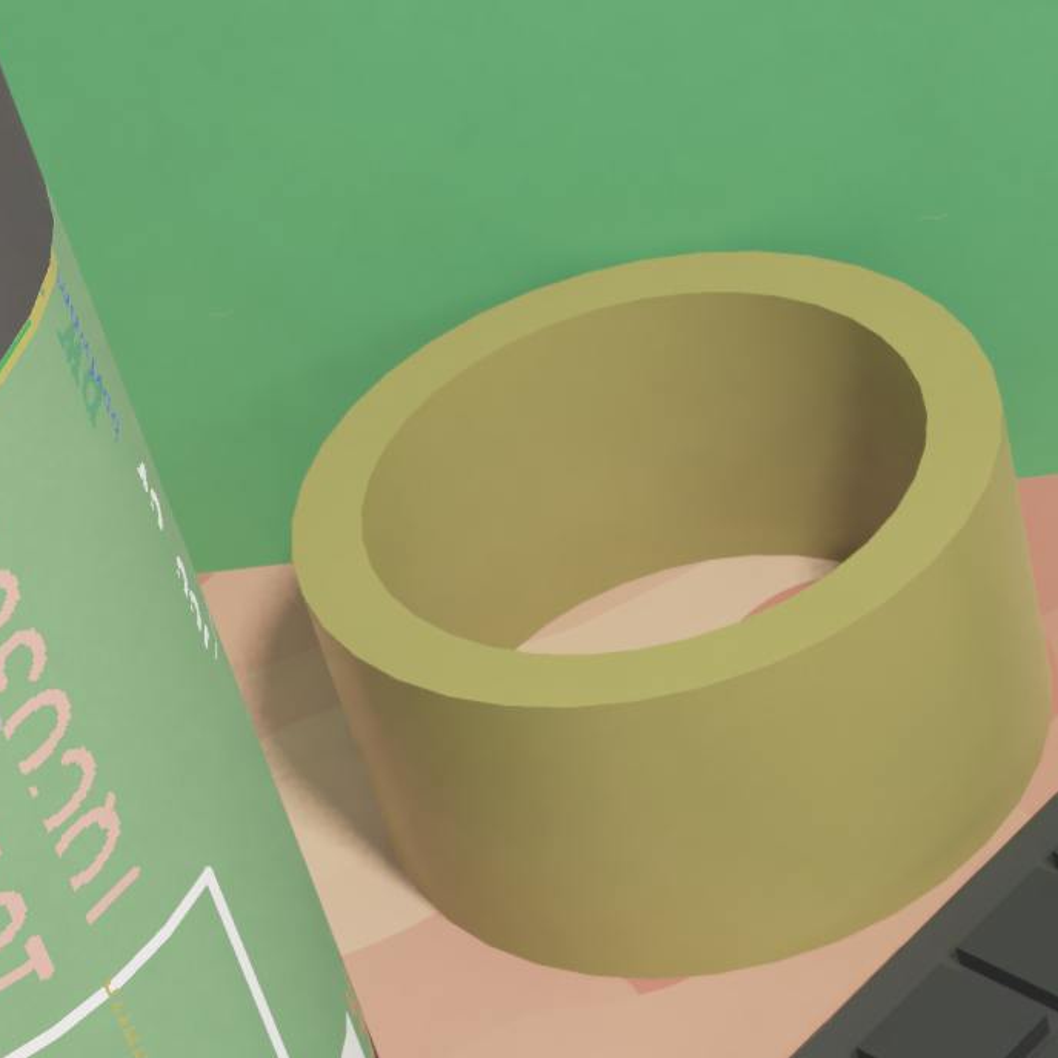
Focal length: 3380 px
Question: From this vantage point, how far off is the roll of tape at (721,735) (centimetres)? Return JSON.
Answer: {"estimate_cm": 41.2}

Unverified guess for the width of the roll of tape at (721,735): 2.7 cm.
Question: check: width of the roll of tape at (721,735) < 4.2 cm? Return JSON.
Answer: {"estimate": false}

